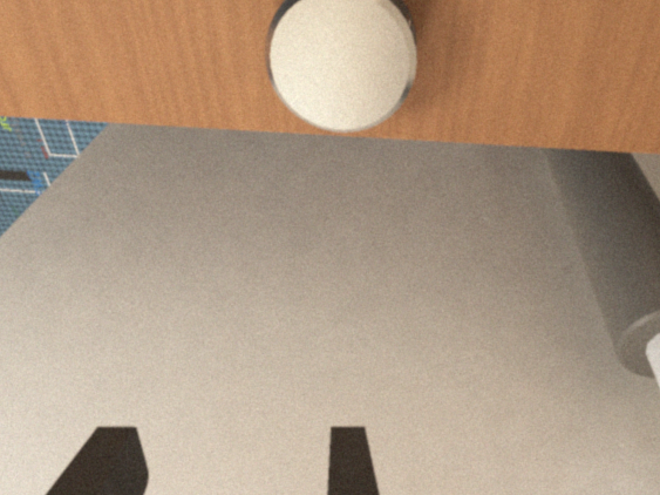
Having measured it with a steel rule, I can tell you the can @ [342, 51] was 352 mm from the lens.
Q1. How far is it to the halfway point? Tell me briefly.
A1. That would be 176 mm.

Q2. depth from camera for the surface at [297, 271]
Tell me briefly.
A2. The depth at the surface at [297, 271] is 762 mm.

